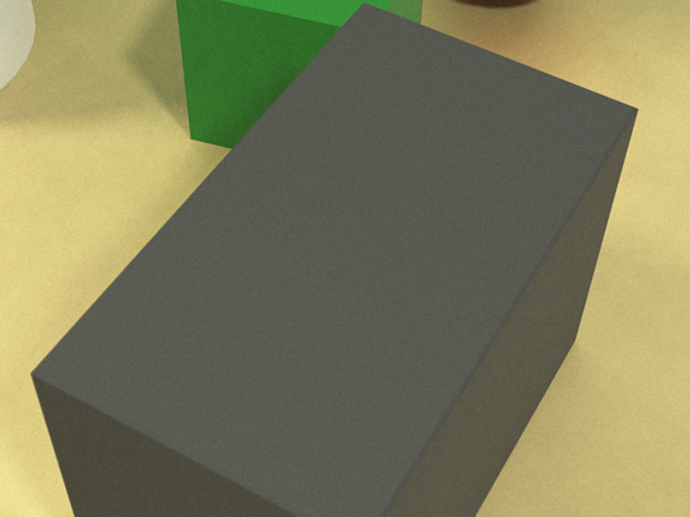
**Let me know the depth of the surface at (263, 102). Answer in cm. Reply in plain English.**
Maybe 36 cm.

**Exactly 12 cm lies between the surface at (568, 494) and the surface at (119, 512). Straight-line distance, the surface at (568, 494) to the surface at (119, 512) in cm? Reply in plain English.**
That's given as 12 cm.

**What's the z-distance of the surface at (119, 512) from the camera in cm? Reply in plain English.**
It's 26 cm away.

